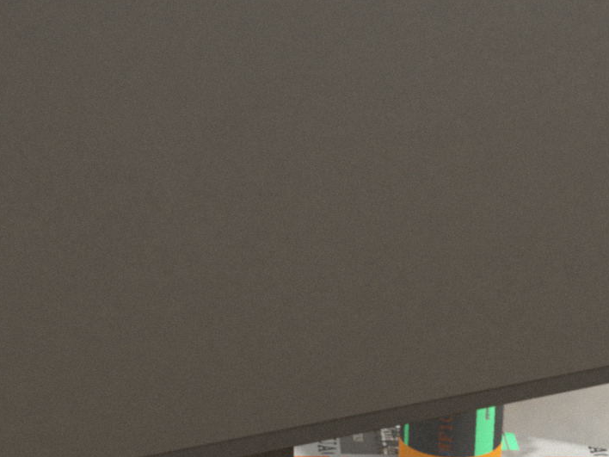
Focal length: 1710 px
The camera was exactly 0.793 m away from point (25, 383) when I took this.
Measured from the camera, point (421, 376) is 0.897 m away.
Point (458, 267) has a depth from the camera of 0.888 m.
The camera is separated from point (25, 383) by 0.793 m.
